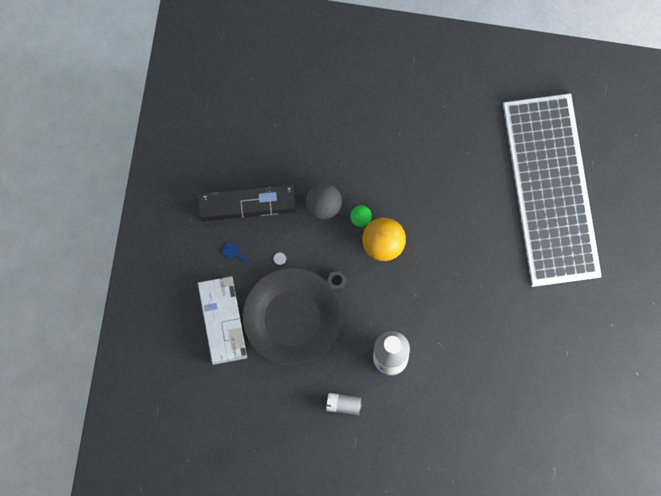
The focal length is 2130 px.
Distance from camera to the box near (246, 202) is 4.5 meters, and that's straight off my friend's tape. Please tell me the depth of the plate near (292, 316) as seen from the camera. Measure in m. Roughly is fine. 4.5
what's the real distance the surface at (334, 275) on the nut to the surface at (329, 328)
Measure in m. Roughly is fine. 0.1
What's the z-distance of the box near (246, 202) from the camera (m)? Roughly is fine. 4.5
